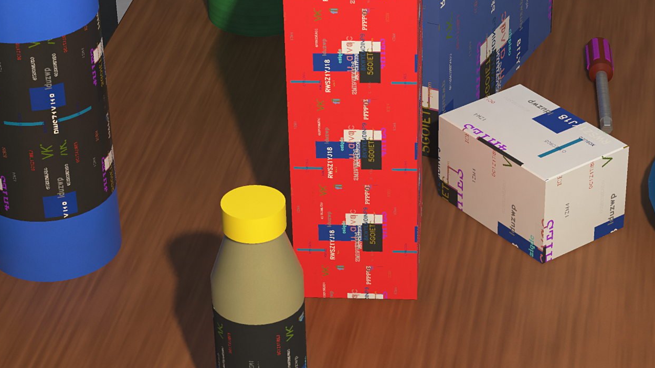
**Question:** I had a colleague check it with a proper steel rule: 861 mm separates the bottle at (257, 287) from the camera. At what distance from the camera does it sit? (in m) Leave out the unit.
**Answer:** 0.861

